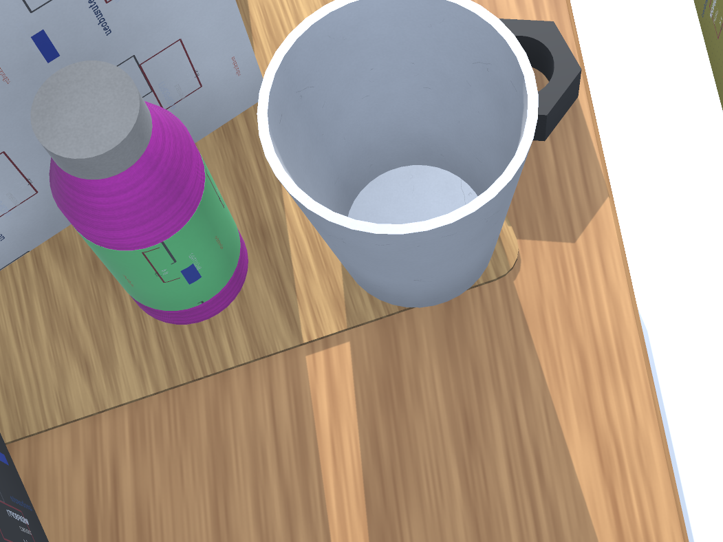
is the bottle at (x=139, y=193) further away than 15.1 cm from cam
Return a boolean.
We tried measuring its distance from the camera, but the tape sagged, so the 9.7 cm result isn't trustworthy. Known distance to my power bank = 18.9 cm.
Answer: True
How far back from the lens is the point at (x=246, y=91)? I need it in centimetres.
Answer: 45.3
